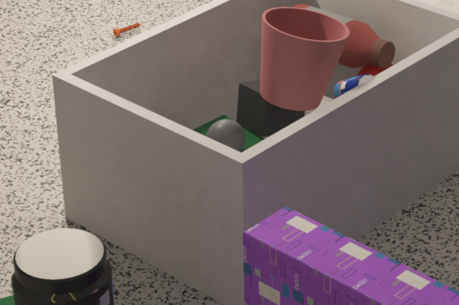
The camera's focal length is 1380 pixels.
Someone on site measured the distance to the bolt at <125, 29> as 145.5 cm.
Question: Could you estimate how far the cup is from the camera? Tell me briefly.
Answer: 107.7 cm from the camera.

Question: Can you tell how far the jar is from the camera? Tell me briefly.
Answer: The depth is 89.7 cm.

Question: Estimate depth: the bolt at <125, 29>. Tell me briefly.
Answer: Based on your figure, 145.5 cm.

